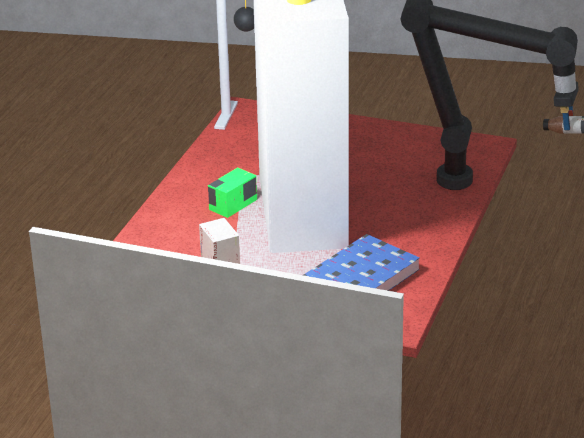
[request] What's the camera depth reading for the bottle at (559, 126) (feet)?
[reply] 13.7 ft.
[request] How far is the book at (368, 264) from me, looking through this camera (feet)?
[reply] 13 ft.
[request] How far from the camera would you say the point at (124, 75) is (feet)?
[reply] 22.3 ft.
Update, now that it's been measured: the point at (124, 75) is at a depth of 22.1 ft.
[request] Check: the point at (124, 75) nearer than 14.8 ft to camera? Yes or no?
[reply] No.
